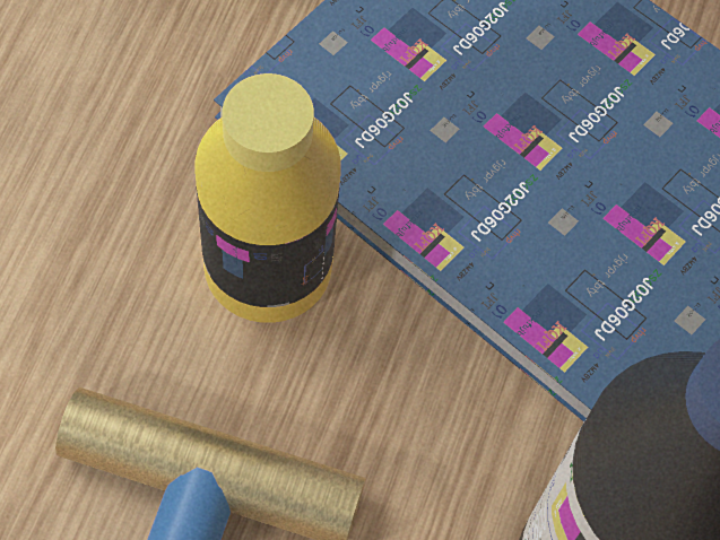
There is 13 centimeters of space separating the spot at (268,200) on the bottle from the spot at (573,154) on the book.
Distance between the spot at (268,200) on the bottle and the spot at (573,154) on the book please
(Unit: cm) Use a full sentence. The Euclidean distance from the spot at (268,200) on the bottle to the spot at (573,154) on the book measures 13 centimeters.
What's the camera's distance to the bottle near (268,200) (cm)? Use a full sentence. Measured from the camera, the bottle near (268,200) is 42 centimeters away.
